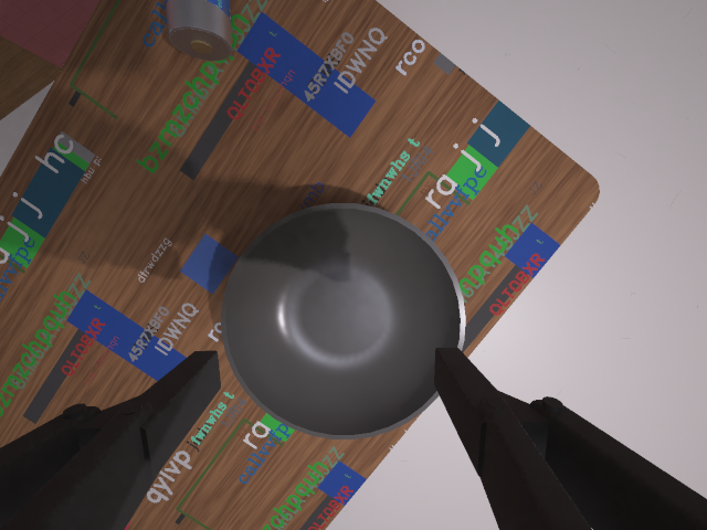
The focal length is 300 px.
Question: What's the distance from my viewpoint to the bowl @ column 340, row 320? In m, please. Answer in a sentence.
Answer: The depth of the bowl @ column 340, row 320 is 0.205 meters.

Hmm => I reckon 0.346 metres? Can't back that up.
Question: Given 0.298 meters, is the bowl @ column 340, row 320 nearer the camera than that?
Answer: yes

